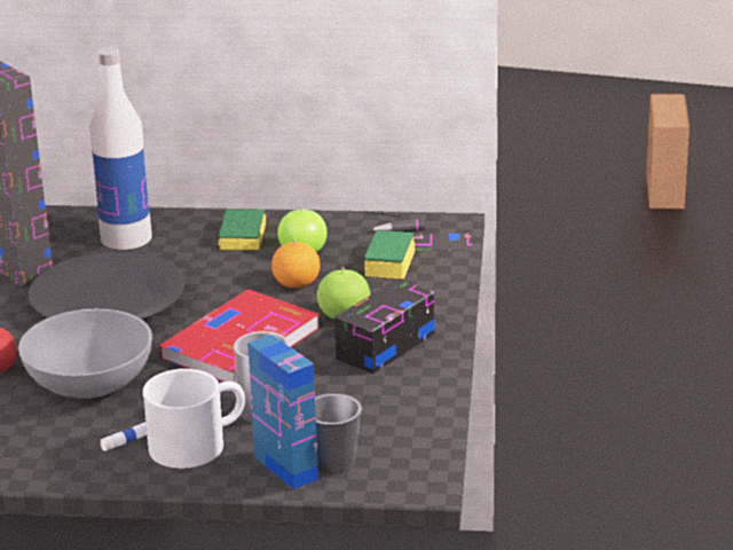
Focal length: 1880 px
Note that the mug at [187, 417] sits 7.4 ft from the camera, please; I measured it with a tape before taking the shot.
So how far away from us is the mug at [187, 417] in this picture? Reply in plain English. 7.4 ft from the camera.
